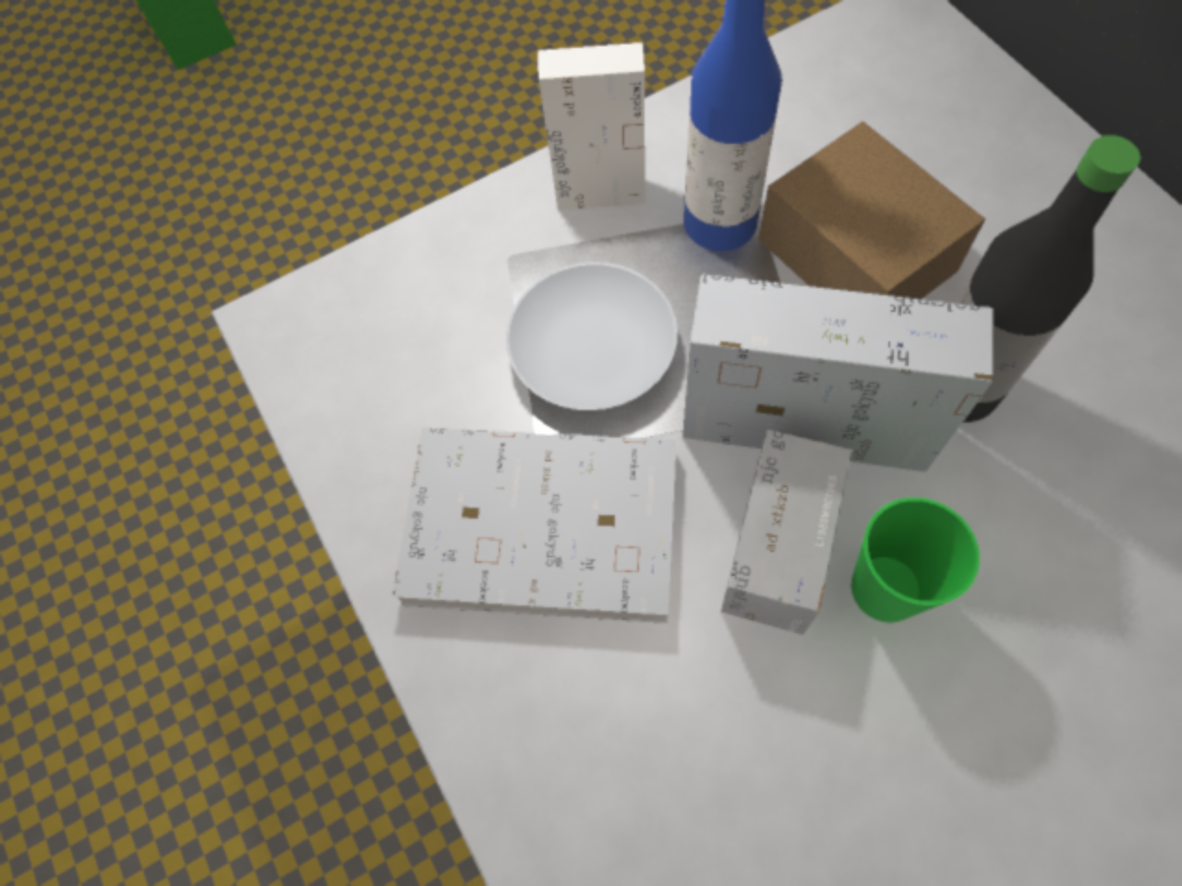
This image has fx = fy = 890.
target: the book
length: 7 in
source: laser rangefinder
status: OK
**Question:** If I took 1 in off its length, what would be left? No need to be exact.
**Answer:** 6 in

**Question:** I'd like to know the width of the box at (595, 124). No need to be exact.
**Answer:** Roughly 3 in

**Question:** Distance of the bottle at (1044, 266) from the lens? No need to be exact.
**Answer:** Roughly 19 in

